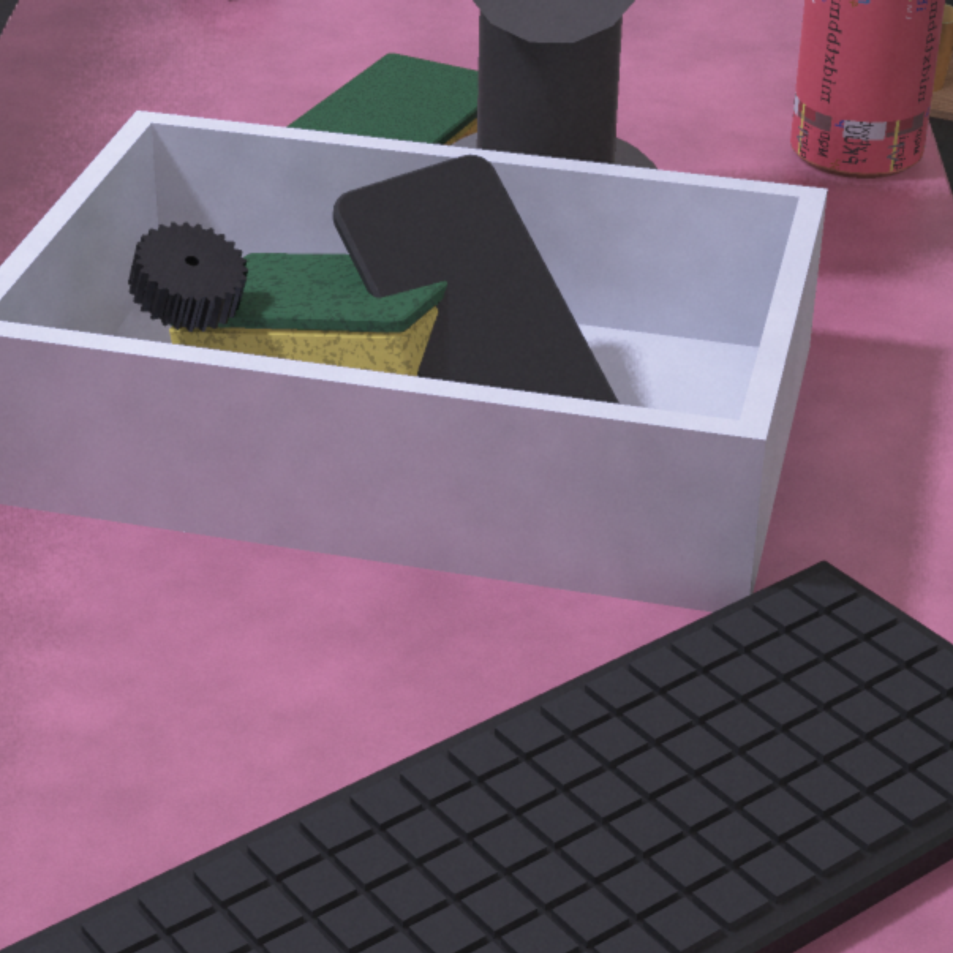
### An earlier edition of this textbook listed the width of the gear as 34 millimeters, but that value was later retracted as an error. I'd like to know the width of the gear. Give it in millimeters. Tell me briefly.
The width across the gear works out to 43 millimeters.

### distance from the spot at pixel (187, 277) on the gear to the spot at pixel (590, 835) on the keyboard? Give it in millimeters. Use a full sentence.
Measured in 3D, the distance from the spot at pixel (187, 277) on the gear to the spot at pixel (590, 835) on the keyboard is 298 millimeters.

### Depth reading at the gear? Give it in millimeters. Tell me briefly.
The gear is at a depth of 878 millimeters.

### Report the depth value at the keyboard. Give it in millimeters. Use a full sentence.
The keyboard has a depth from the camera of 695 millimeters.

